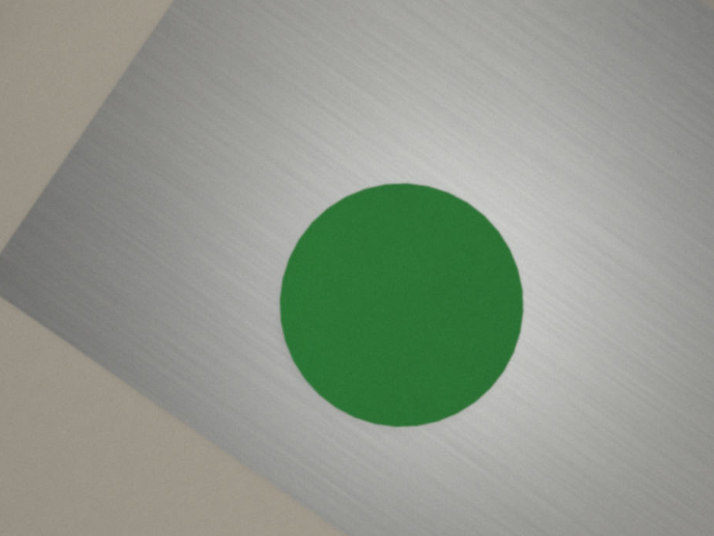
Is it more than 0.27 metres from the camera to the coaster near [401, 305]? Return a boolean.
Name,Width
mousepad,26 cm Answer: true
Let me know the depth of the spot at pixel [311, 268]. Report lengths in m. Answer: roughly 0.405 metres
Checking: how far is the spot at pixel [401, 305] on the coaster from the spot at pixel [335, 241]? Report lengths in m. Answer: roughly 0.034 metres
